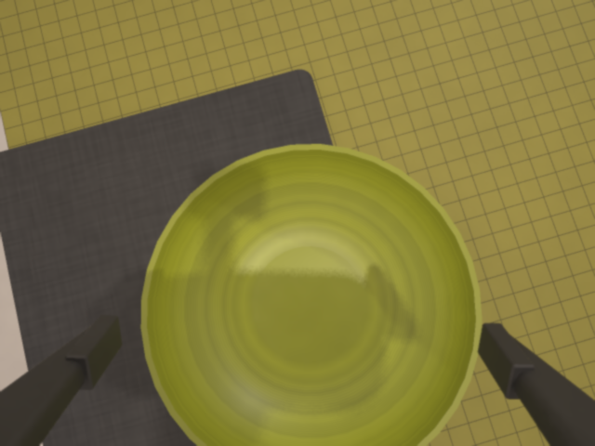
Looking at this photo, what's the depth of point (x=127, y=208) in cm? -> 26.8
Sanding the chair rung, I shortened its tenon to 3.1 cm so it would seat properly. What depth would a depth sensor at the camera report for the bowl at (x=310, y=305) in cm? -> 25.5
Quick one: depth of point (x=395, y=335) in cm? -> 24.8
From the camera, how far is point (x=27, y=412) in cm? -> 9.3
